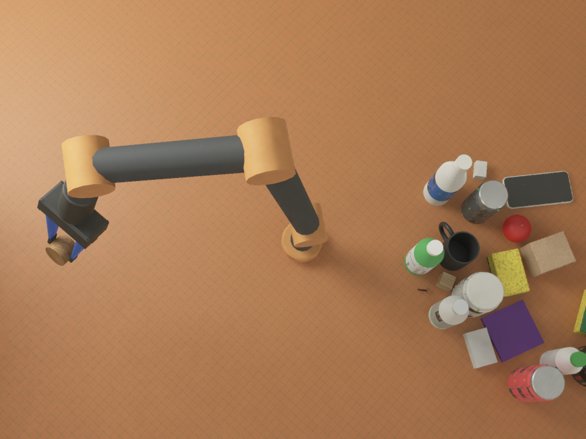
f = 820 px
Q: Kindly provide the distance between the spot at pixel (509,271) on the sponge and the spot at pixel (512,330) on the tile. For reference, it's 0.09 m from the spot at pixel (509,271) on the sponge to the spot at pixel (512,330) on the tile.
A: 0.09 m
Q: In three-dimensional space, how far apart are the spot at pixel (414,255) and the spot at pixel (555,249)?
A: 0.22 m
